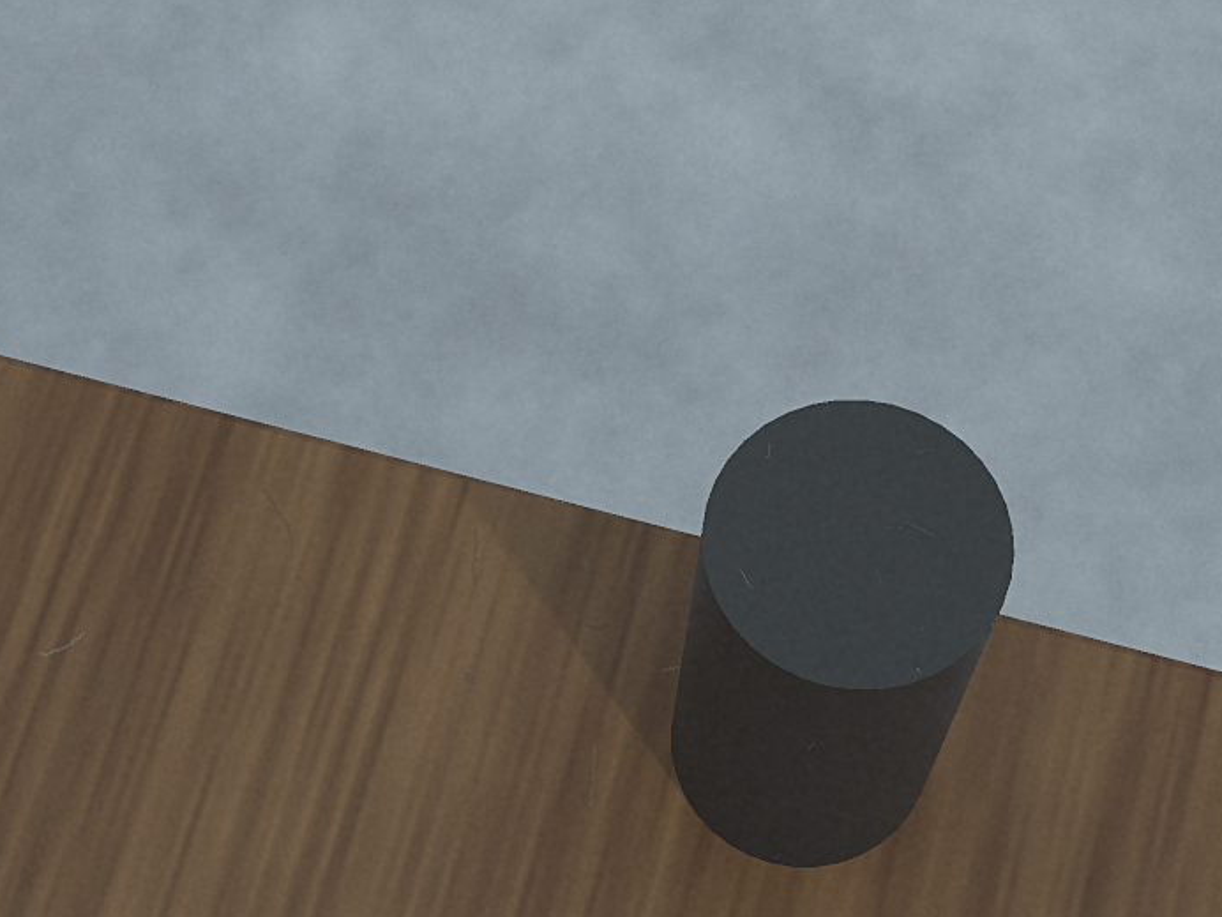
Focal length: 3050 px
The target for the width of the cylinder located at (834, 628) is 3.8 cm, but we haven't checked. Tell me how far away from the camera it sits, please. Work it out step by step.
True span ≈ 4.1 cm
Endpoints: (688, 610), (979, 658)
Span in the image = √((979 − 688)² + (658 − 610)²) = 295 px
Depth = focal length × true span ÷ span in the image = 3050 × 4.1 ÷ 295 = 42.4 cm
